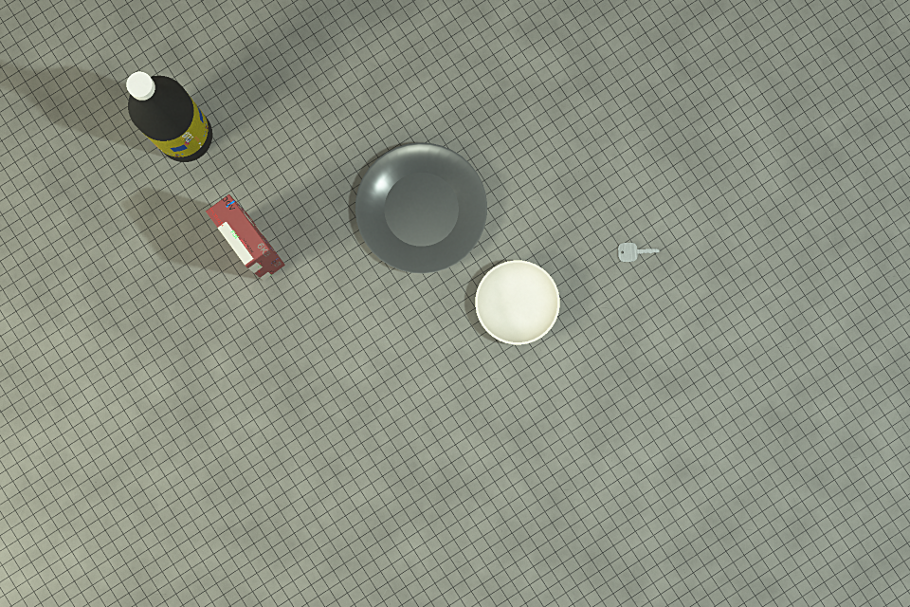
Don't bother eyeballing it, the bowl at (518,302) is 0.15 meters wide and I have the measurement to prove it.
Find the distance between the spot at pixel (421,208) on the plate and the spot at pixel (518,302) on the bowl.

0.24 meters

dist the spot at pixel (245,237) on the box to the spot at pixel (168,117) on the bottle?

0.23 meters

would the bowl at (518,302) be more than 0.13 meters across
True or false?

true

